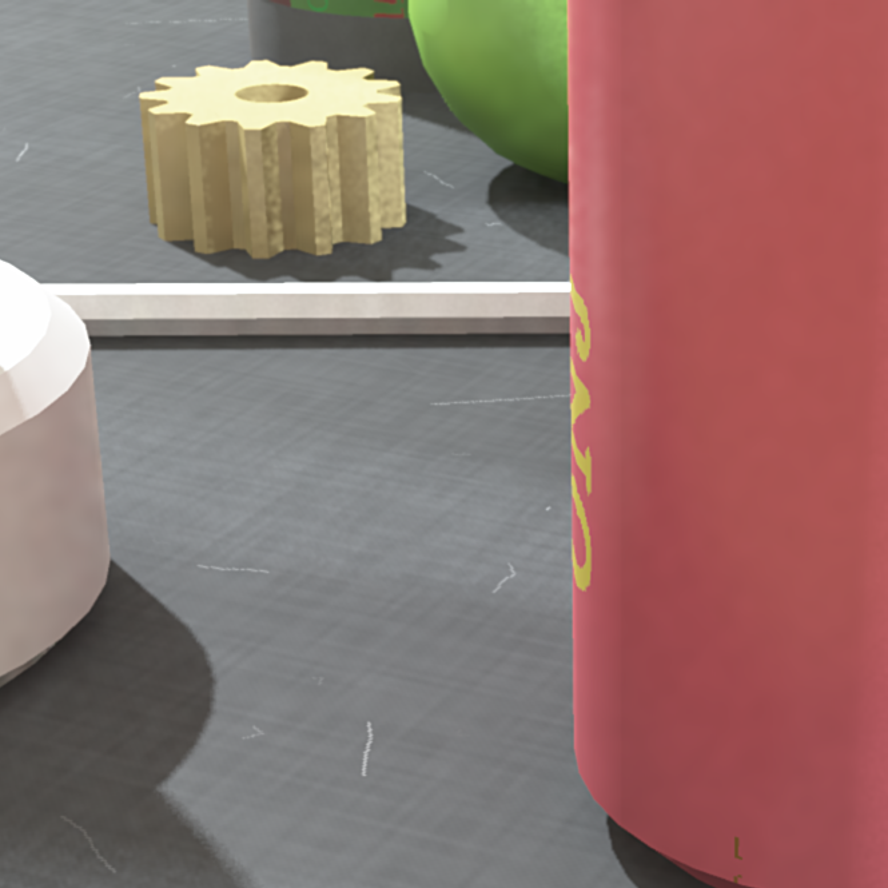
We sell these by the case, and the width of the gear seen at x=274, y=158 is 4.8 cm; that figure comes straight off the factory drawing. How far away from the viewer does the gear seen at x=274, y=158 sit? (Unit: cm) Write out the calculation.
Physical span = 4.8 cm (as stated)
Edges: (145, 168), (402, 150)
Apparent span = sqrt((402 - 145)^2 + (168 - 150)^2) = 258 px
Focal length: about 2580 px
Depth = focal length * physical span / apparent span = 2580 * 4.8 / 258 = 48.0 cm
